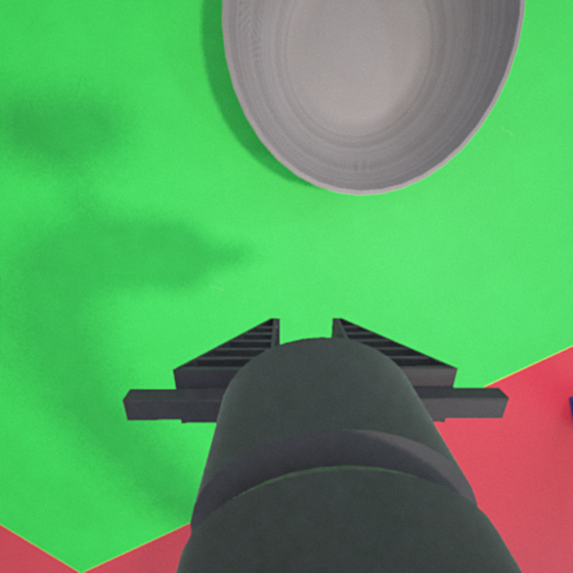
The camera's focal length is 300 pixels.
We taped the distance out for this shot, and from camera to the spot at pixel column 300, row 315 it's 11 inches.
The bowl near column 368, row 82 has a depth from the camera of 8.3 inches.
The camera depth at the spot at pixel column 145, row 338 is 10.7 inches.
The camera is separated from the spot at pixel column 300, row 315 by 11 inches.
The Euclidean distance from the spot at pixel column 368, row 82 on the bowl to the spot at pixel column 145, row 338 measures 10.7 inches.
